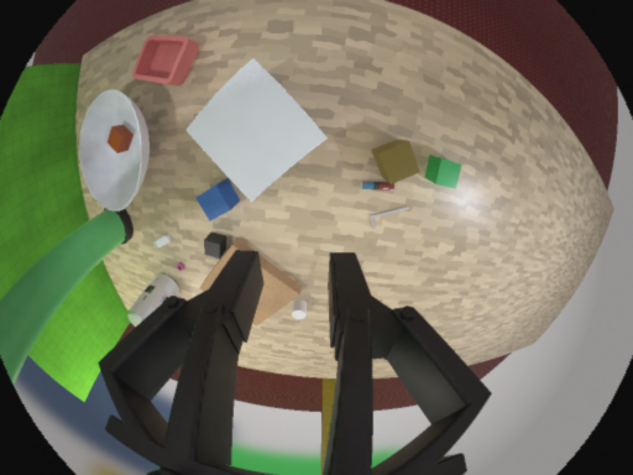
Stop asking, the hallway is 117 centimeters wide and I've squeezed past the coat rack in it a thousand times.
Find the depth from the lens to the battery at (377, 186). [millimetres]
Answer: ~256 mm
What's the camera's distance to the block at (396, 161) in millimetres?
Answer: ~212 mm
